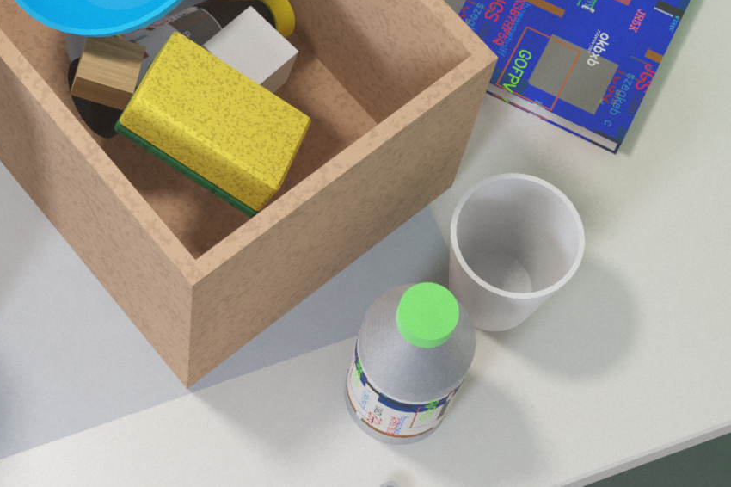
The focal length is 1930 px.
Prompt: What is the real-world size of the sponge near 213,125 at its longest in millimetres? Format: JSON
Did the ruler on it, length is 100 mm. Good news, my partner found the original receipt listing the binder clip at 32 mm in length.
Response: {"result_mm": 100}

